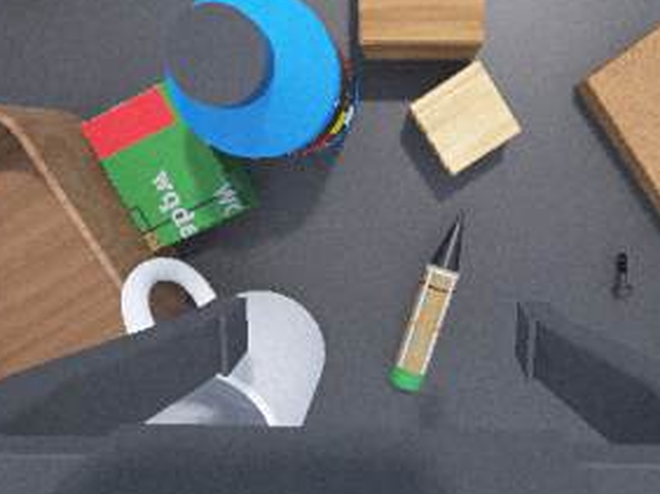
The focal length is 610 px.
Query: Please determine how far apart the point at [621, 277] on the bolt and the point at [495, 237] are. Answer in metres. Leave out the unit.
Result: 0.072
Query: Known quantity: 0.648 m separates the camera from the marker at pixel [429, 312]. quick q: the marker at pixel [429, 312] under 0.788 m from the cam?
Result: yes
